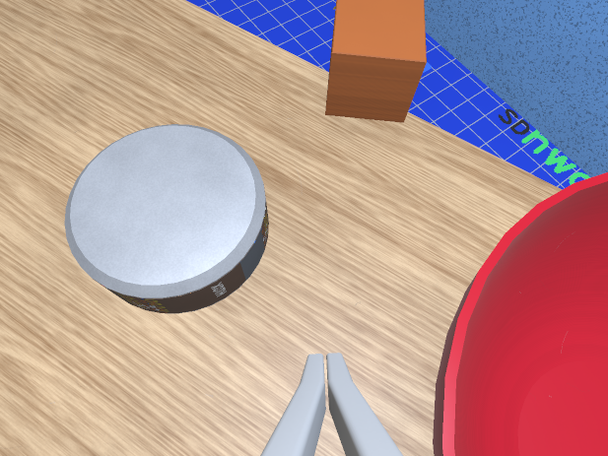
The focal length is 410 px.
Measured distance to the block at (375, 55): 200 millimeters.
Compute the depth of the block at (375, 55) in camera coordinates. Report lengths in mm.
200 millimeters
